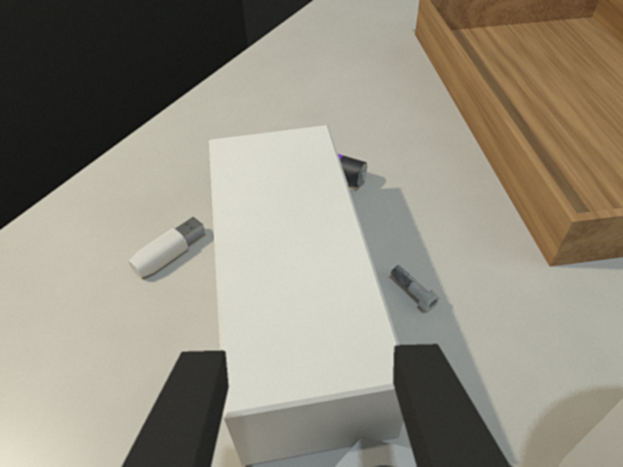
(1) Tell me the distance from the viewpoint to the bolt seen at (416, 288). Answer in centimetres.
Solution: Roughly 22 cm
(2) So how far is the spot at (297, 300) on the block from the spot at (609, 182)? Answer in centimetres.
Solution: Roughly 19.4 cm
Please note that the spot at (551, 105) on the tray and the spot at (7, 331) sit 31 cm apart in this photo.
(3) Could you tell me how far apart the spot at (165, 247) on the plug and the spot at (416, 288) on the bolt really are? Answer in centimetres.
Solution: Roughly 11.2 cm
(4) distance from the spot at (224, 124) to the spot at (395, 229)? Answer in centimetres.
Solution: Roughly 12.9 cm
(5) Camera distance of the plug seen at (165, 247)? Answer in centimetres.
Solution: Roughly 22.8 cm
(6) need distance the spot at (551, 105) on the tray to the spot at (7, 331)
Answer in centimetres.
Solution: 31 cm
